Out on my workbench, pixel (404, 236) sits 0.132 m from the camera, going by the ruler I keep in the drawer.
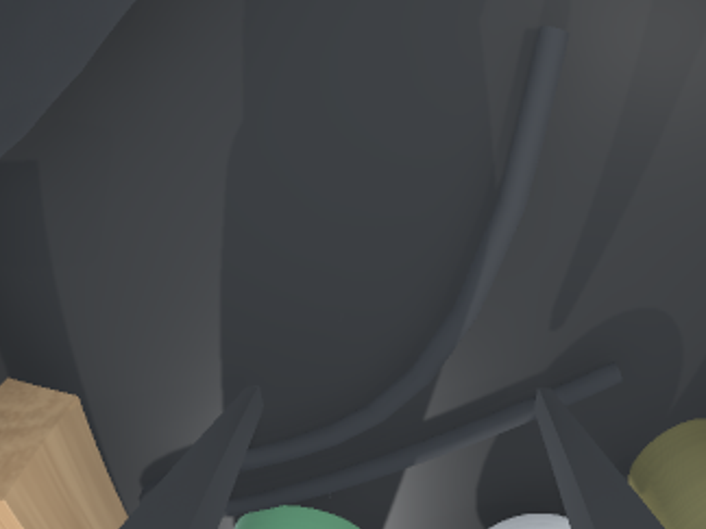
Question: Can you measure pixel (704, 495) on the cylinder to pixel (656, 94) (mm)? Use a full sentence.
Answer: A straight line from pixel (704, 495) on the cylinder to pixel (656, 94) would be 142 millimeters long.

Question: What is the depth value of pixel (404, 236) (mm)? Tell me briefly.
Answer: The range from the camera to pixel (404, 236) is 132 millimeters.

